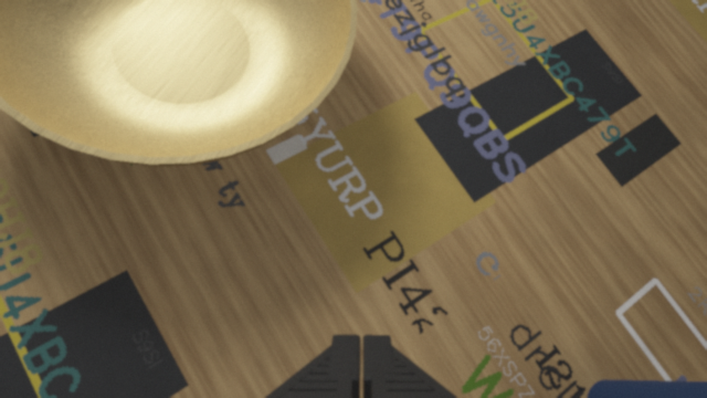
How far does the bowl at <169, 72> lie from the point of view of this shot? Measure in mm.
244 mm.
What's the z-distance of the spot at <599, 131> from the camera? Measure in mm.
292 mm.
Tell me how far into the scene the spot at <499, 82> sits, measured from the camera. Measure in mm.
289 mm.
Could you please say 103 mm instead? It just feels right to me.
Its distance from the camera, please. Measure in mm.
289 mm.
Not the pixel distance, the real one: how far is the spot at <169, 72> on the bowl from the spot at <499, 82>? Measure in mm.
190 mm.
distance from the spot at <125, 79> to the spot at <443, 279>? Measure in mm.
190 mm.
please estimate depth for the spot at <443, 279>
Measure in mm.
239 mm.
